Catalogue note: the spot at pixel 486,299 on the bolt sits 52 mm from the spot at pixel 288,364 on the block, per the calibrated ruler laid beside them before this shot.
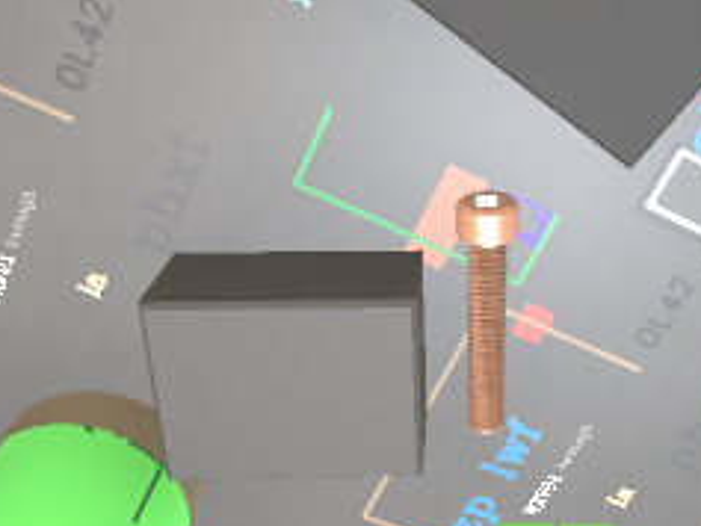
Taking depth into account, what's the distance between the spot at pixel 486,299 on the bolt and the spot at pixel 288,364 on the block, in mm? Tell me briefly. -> Straight line: 52 mm.
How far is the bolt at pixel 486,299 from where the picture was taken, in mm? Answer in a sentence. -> That's 221 mm.
